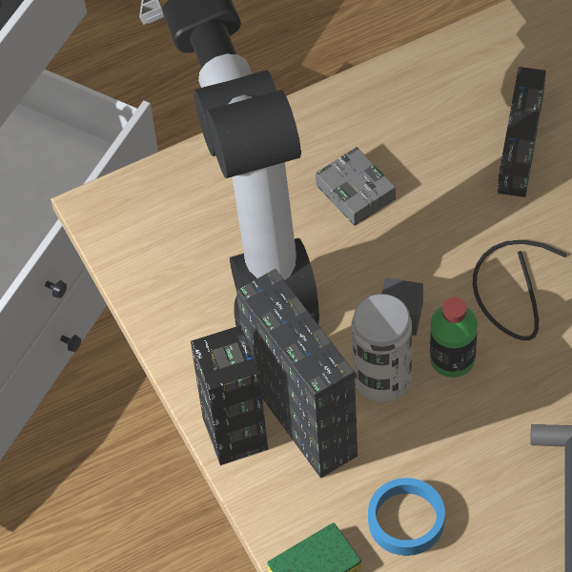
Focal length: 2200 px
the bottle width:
0.06 m.
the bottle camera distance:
2.76 m.
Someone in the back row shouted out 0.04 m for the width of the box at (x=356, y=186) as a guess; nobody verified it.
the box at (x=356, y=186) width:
0.09 m.
